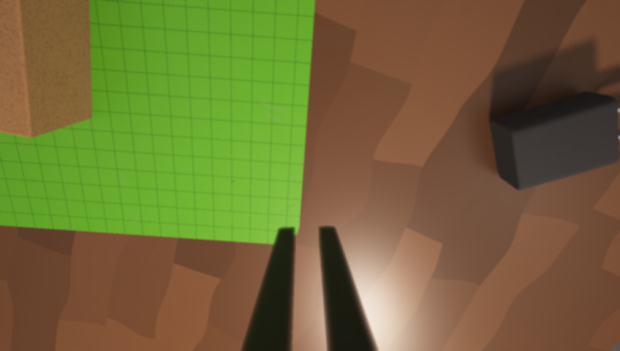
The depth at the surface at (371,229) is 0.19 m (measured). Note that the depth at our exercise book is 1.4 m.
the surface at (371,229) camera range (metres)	0.19
